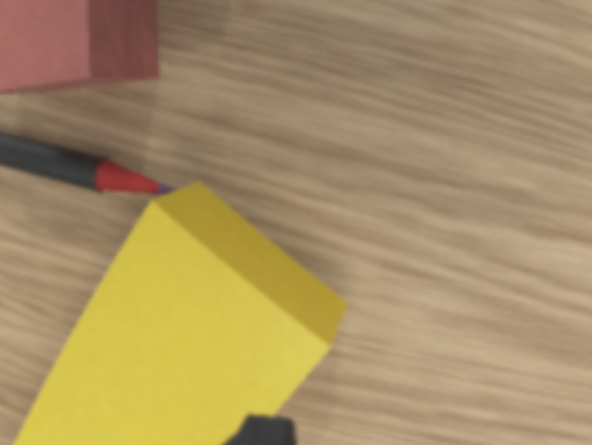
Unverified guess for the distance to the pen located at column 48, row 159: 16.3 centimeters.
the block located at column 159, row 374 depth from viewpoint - 15.7 centimeters
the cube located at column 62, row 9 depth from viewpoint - 13.5 centimeters
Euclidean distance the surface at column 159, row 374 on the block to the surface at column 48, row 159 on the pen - 7 centimeters
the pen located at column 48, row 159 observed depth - 17.6 centimeters
